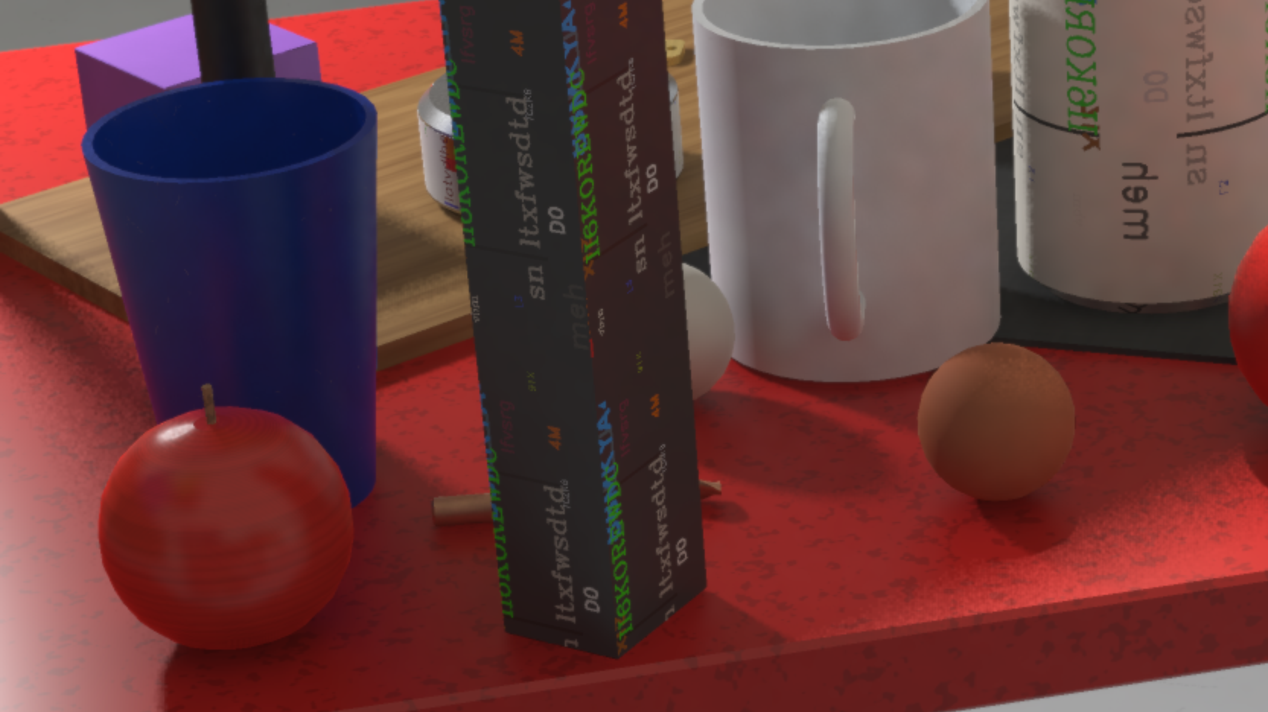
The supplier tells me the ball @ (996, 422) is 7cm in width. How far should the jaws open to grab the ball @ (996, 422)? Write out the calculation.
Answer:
True size = 7.0 cm (from the question)
So the width is 7.0 cm.
